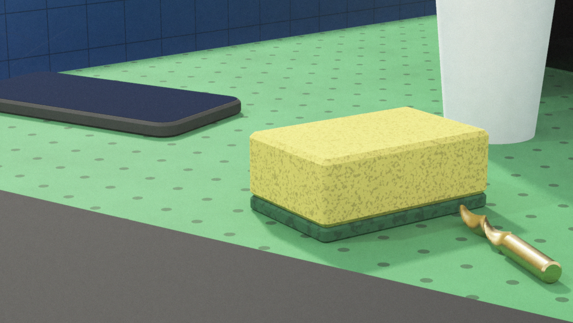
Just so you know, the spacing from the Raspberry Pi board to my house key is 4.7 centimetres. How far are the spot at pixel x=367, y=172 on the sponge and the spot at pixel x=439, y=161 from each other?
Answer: 3.7 centimetres
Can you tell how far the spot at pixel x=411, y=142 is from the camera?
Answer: It's roughly 49.7 centimetres from the lens.
